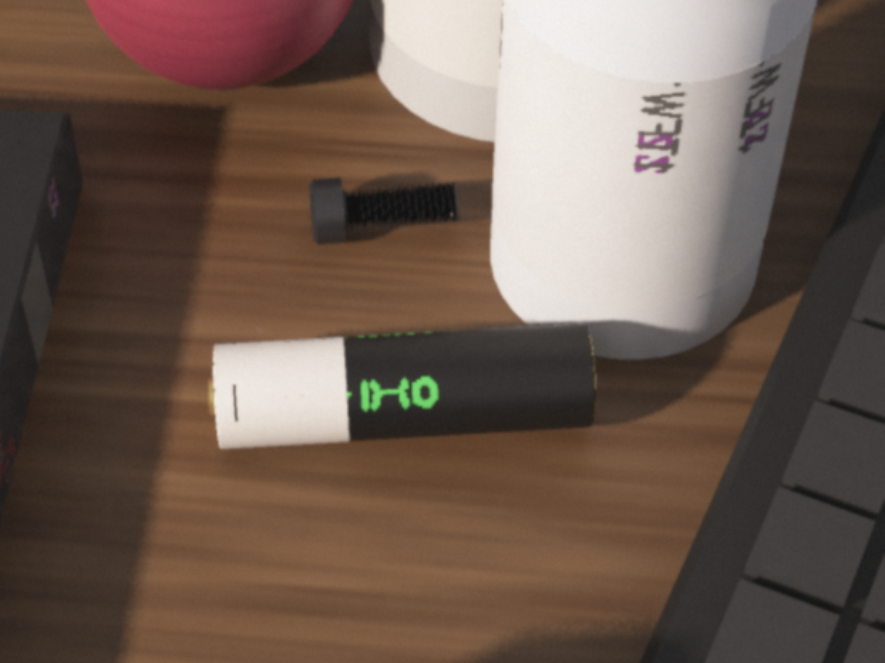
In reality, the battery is 1.8 centimetres wide.
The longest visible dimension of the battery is 6.6 centimetres.
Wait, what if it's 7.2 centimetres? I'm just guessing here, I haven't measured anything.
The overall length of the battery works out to 6.6 centimetres.
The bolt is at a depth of 36.6 centimetres.
